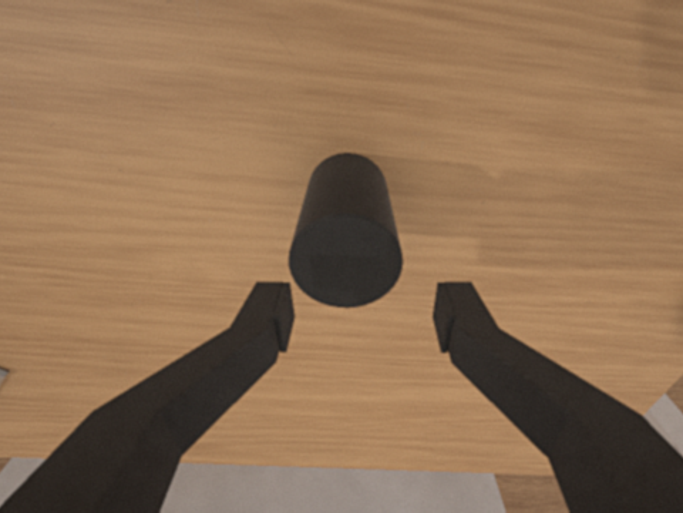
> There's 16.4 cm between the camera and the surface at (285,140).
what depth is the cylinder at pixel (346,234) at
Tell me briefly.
11.4 cm.
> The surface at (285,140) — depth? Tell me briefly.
16.4 cm, going by the figure you gave.
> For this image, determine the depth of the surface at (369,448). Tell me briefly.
Depth: 31.6 cm.
